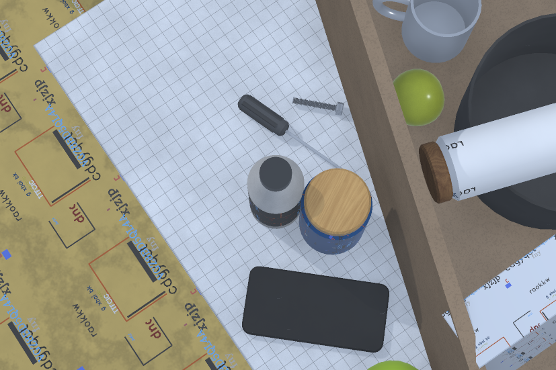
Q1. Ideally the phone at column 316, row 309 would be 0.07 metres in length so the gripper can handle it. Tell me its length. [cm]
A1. 14.4

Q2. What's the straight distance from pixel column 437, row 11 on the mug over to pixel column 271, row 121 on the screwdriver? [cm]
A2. 21.9

